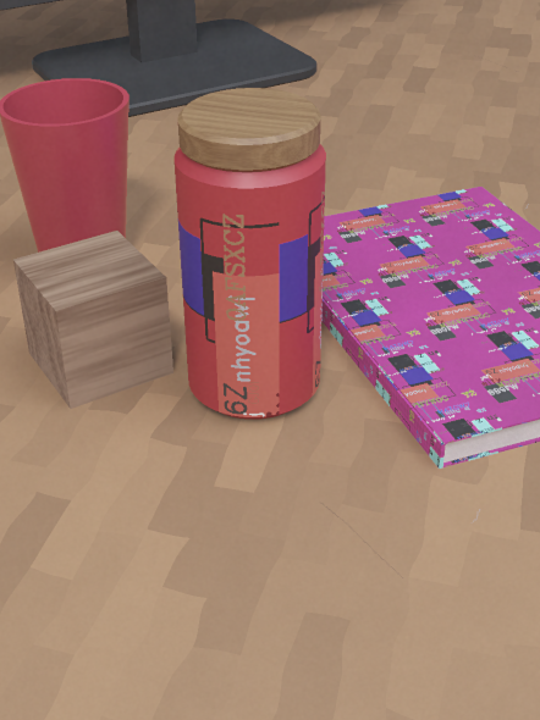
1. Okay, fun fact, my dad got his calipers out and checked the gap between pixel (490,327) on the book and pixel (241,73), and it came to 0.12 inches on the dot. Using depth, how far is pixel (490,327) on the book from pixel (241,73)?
Roughly 16.9 inches. The 0.12 inches figure must have the wrong number or unit.
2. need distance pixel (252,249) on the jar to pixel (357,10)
27.4 inches
